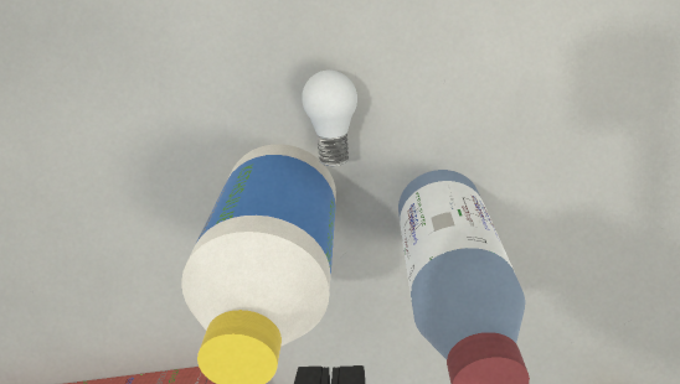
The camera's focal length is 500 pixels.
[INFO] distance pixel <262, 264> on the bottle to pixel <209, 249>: 2.5 cm.
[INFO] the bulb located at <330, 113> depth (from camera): 25.1 cm.
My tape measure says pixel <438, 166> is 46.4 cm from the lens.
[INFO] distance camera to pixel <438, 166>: 46.4 cm.
